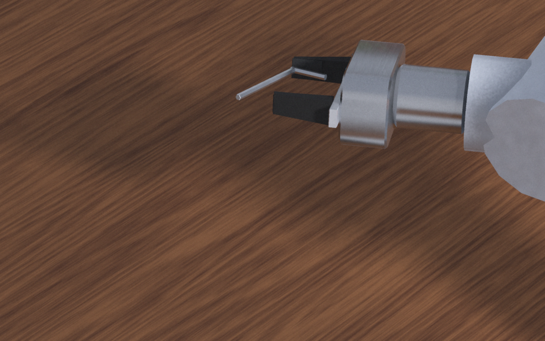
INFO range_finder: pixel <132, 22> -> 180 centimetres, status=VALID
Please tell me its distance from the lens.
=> I'll go with the given 180 centimetres.
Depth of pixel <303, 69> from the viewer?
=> The depth is 141 centimetres.
